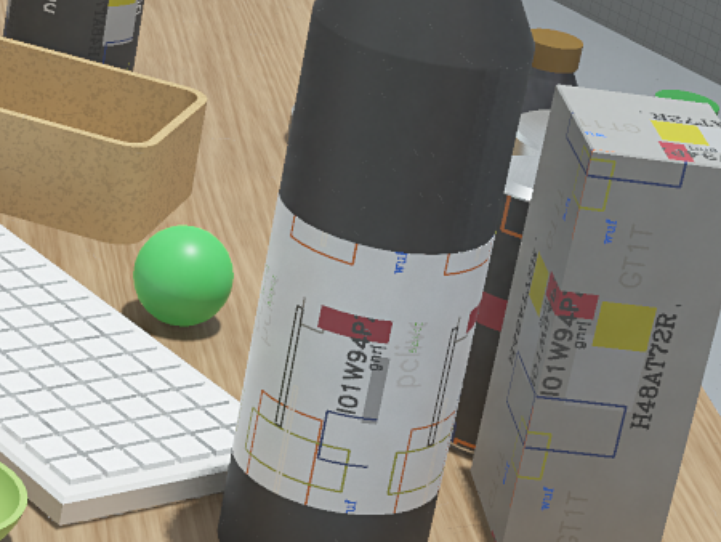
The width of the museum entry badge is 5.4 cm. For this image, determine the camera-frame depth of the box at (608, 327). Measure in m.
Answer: 1.129m
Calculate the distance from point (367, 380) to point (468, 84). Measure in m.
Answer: 0.127m
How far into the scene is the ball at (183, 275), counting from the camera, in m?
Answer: 1.298m
